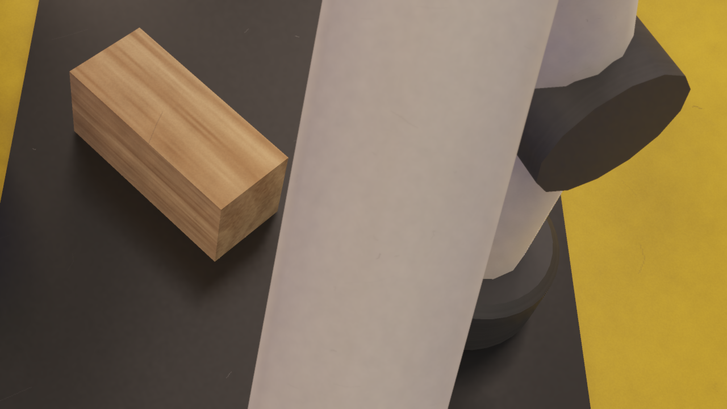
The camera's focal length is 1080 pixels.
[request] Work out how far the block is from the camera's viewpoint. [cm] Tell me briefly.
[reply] It's 40.9 cm away.
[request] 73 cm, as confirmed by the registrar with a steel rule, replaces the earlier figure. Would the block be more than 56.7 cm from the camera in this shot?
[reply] yep
